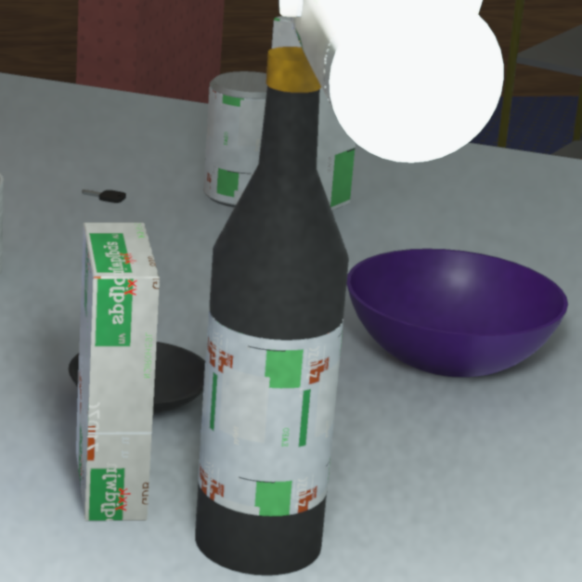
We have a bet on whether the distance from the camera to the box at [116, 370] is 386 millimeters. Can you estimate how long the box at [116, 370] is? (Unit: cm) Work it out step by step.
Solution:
Depth ~ 103.4 cm
Edge pixels: (112, 520), (122, 223)
Size in the image = sqrt((122 - 112)**2 + (520 - 223)**2) = 297 px
Focal length ~ 1700 px
Real size = depth * size in the image / focal length = 103.4 * 297 / 1700 = 18.1 cm
